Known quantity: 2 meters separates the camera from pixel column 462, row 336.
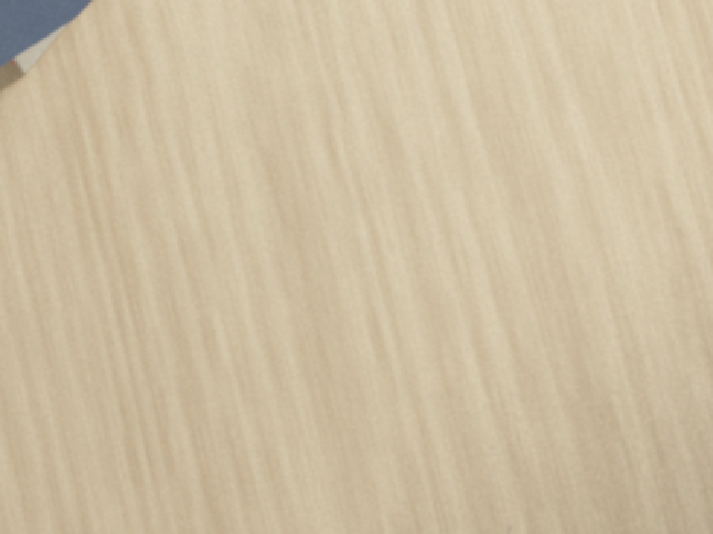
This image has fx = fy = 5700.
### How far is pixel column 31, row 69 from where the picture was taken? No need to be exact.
~2.1 meters.

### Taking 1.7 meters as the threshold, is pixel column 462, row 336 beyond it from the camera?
Yes.

